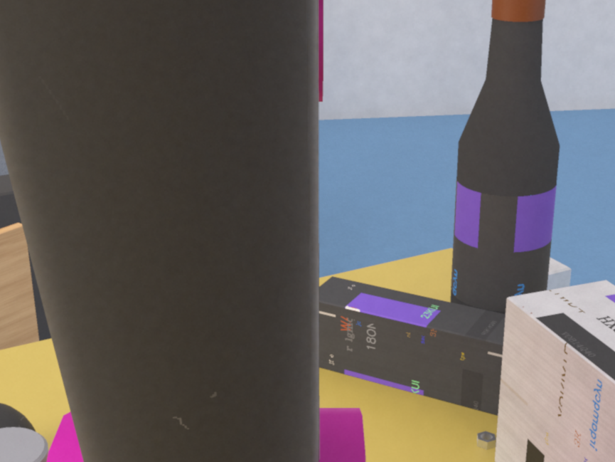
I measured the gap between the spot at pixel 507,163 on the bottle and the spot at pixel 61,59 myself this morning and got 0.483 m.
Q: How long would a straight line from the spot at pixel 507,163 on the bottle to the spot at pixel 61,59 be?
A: 0.483 m
